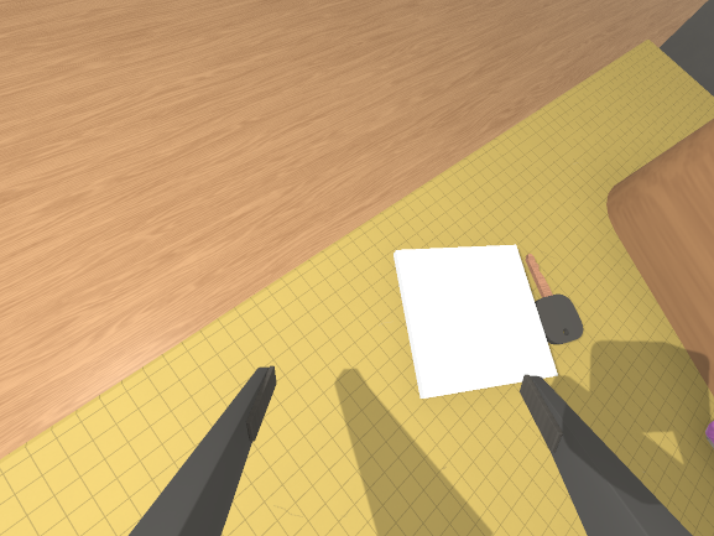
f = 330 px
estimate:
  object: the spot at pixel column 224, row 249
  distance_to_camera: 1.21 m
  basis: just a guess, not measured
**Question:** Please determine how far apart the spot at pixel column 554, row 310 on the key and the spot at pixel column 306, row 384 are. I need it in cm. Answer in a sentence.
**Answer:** The distance from the spot at pixel column 554, row 310 on the key to the spot at pixel column 306, row 384 is 14.7 cm.

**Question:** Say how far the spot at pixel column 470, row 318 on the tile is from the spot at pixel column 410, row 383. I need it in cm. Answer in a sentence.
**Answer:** Between the spot at pixel column 470, row 318 on the tile and the spot at pixel column 410, row 383, the distance is 4.7 cm.

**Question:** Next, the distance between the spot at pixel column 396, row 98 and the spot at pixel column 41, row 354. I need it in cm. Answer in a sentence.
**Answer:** The straight-line distance between the spot at pixel column 396, row 98 and the spot at pixel column 41, row 354 is 128.9 cm.

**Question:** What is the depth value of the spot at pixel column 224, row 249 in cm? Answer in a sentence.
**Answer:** The camera is separated from the spot at pixel column 224, row 249 by 92.4 cm.

